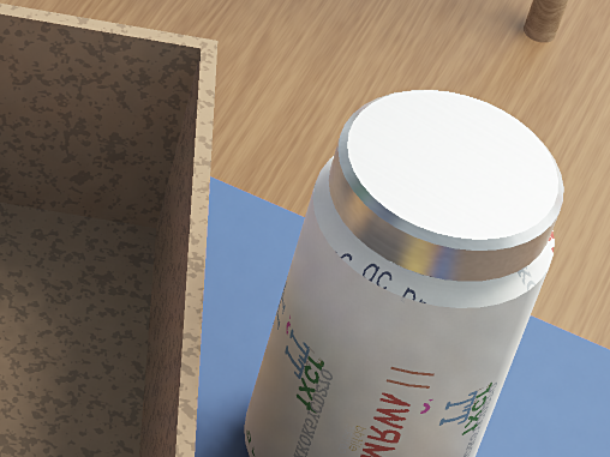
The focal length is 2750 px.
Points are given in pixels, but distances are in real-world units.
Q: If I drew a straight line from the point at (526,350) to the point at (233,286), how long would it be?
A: 90mm
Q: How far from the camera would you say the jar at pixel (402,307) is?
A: 695mm
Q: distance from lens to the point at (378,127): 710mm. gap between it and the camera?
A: 710mm
